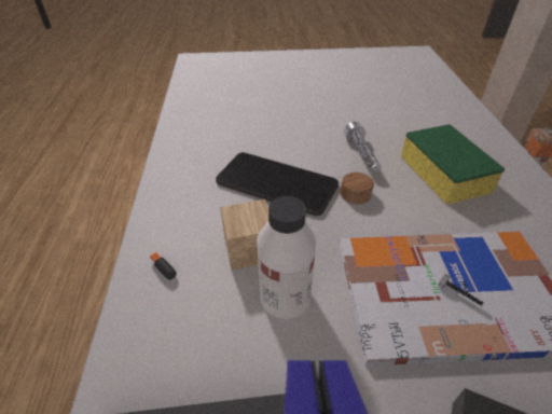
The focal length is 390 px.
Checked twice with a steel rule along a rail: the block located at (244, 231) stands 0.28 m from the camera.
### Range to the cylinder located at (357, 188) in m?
0.344 m

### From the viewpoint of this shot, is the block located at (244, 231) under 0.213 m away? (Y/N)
N

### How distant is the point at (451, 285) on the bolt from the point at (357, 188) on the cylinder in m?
0.114 m

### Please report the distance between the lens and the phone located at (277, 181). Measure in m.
0.367 m

